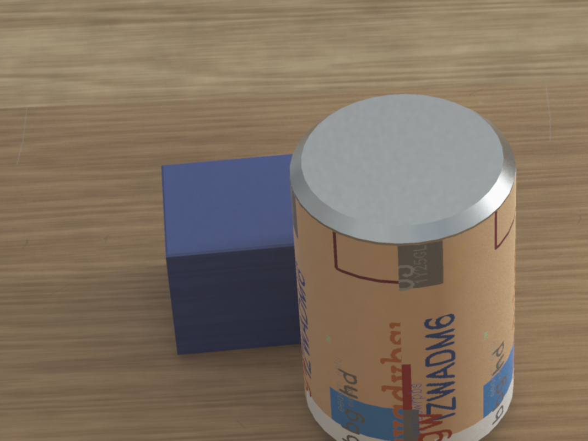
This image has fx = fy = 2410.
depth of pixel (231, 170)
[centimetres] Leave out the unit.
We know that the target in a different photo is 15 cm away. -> 87.6
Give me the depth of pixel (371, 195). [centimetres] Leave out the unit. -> 77.1
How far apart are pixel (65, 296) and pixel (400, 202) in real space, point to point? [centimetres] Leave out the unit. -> 18.5
